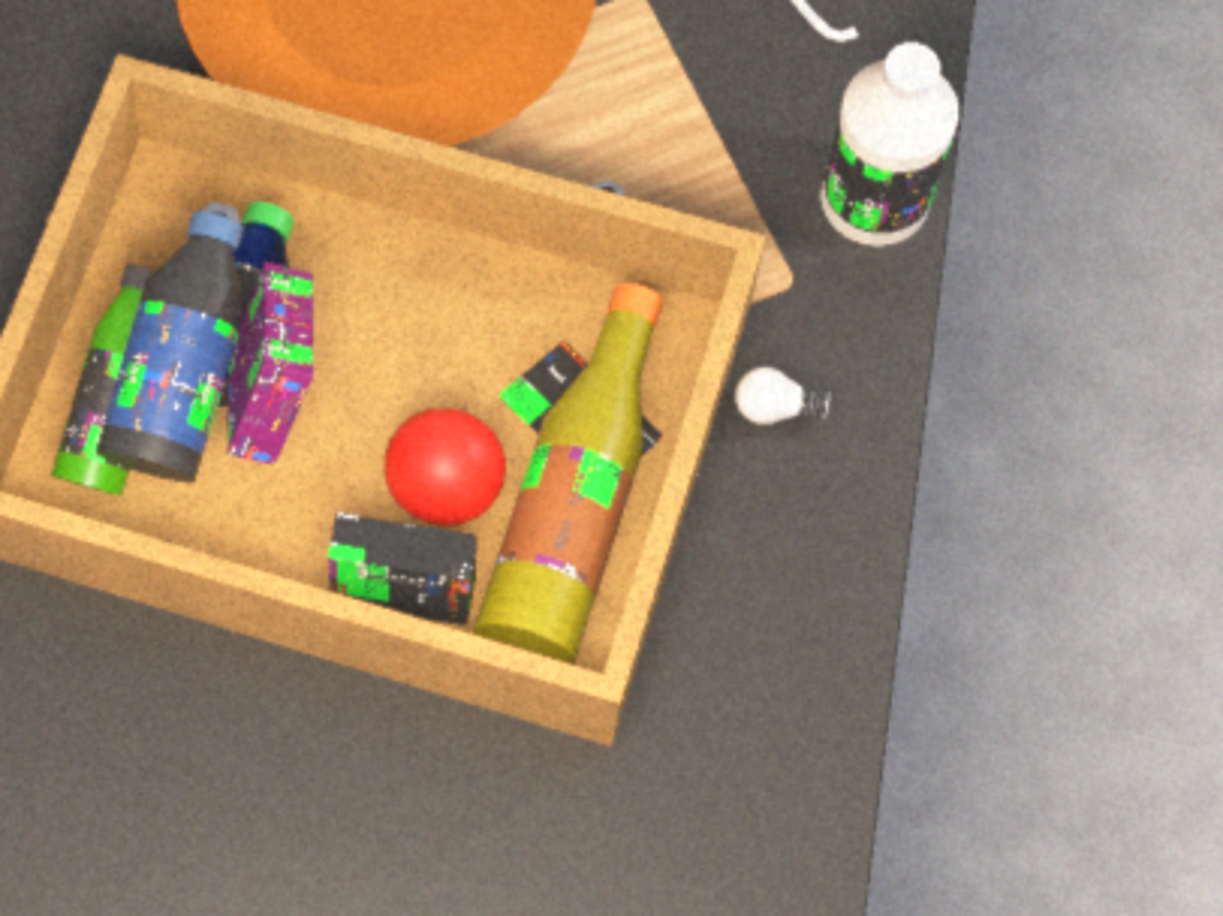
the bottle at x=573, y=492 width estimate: 0.06 meters
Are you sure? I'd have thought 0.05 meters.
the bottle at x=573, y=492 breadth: 0.06 meters
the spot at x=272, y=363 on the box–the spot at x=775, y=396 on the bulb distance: 0.31 meters
